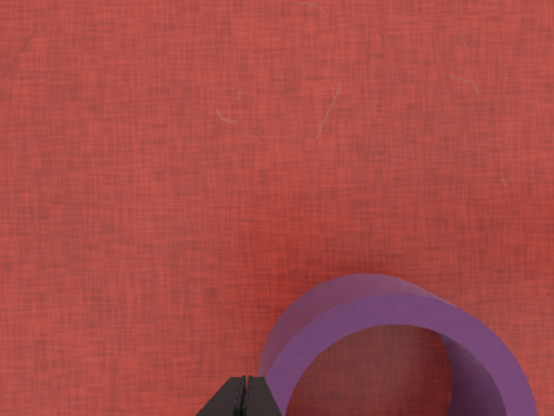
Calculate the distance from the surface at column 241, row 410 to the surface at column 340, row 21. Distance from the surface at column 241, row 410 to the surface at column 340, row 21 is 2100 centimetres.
That 2100 centimetres doesn't fit this picture. I'd estimate 16.2 centimetres.
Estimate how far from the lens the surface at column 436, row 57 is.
Roughly 20 centimetres
